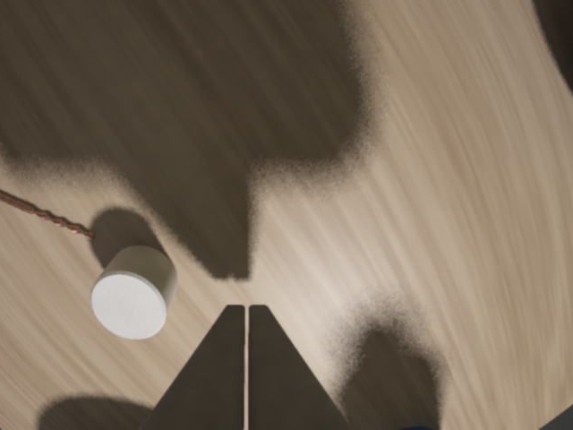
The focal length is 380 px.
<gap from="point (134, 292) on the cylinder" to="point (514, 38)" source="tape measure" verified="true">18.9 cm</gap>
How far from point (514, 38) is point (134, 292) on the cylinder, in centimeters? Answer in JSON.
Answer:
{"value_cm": 18.9}
